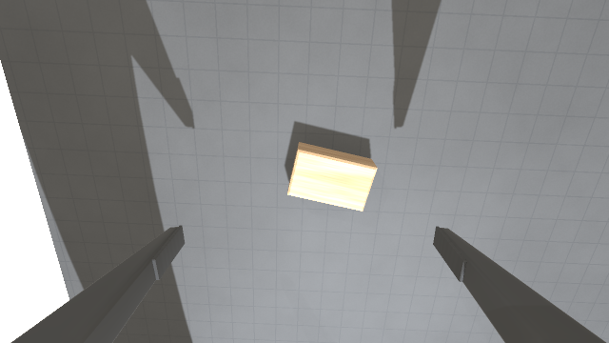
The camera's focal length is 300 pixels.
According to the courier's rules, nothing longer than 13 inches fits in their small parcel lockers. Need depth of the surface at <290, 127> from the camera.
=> 7 inches
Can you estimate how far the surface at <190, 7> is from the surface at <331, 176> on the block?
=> 4 inches
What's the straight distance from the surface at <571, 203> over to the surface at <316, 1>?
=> 8 inches
